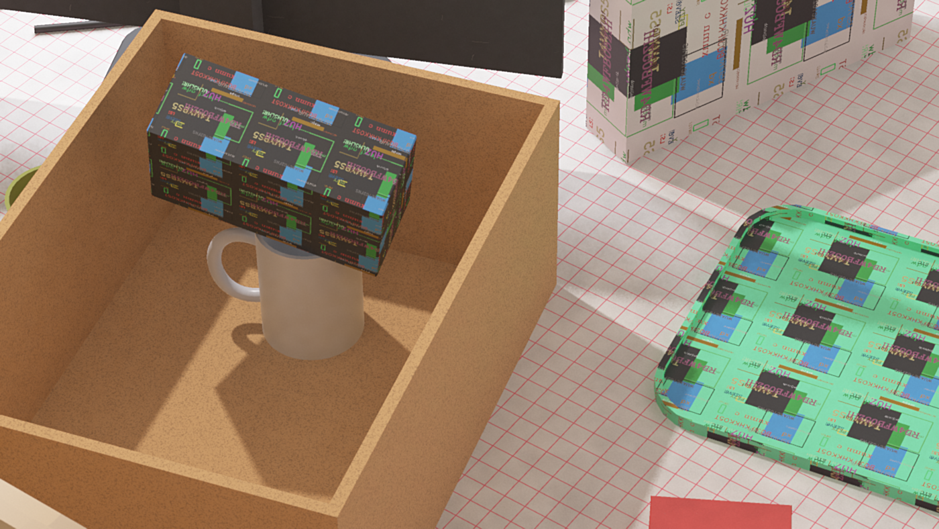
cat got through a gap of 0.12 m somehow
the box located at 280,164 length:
0.18 m
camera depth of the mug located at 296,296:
1.86 m
